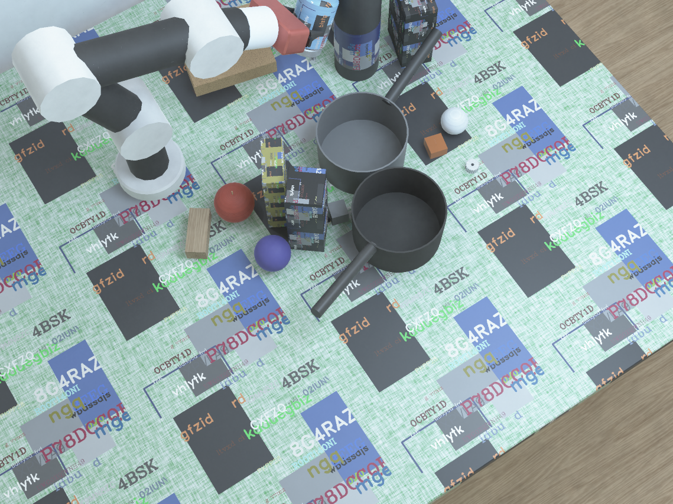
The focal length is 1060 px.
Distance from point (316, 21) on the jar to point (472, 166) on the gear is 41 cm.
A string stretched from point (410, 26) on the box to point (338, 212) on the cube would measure 38 cm.
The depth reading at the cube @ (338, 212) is 195 cm.
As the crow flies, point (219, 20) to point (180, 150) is 37 cm.
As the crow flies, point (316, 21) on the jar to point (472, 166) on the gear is 41 cm.
